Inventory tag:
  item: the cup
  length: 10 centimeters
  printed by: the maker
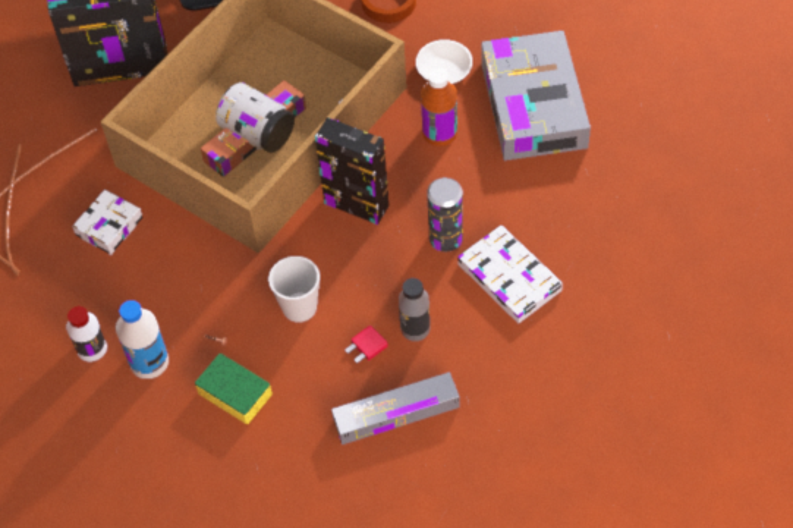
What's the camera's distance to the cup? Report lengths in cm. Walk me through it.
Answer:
Physical size = 10.0 cm, as given
Edge pixels: (294, 257), (294, 320)
Size in the image = 320 - 257 = 63 px
Focal length ≈ 1540 px
Depth = focal length × physical size / size in the image = 1540 × 10.0 / 63 = 244.4 cm
